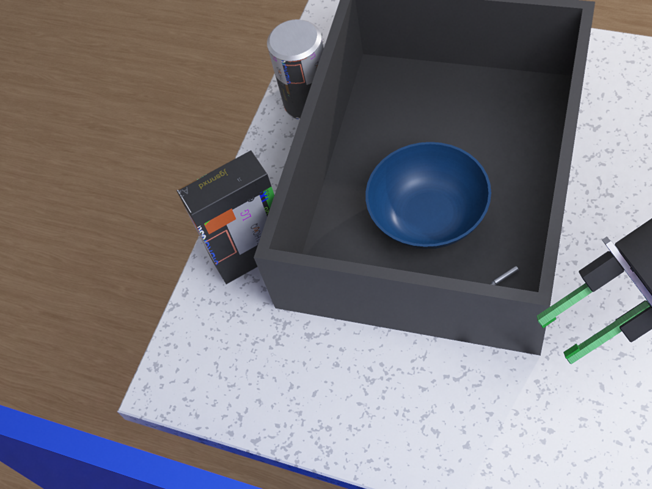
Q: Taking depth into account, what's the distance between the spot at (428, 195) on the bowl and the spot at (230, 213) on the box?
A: Estimated: 25.4cm.
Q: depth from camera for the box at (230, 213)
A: About 92.8cm from the camera.
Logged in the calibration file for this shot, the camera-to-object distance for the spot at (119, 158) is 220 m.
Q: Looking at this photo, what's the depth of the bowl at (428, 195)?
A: The bowl at (428, 195) sits about 104.6cm away.
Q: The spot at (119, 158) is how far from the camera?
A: 220 m can't be right. It looks like about 217.2cm.
